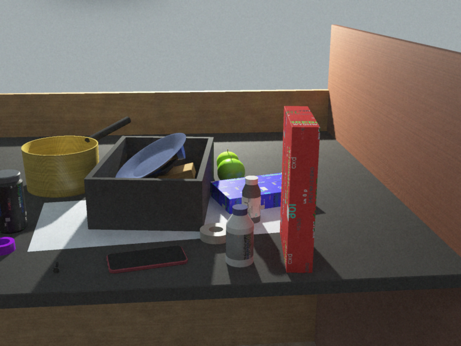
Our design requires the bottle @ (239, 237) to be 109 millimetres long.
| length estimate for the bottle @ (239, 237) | 123 millimetres |
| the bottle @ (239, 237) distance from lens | 1078 millimetres |
